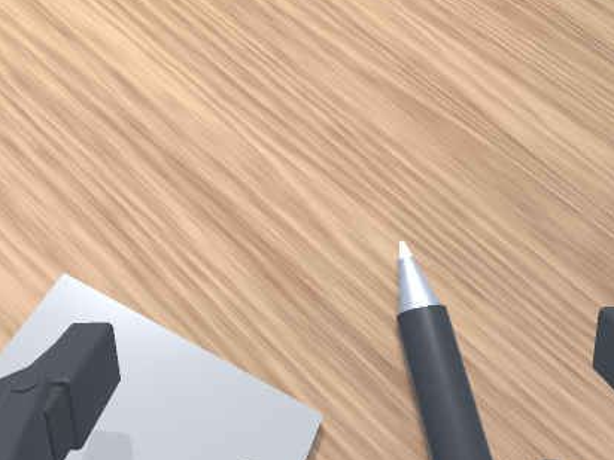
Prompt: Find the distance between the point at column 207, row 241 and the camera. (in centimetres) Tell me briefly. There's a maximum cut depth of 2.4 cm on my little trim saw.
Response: Its depth is about 18.1 centimetres.

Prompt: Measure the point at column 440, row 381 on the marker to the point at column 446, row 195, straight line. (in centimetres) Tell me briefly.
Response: It comes to 8.4 centimetres.

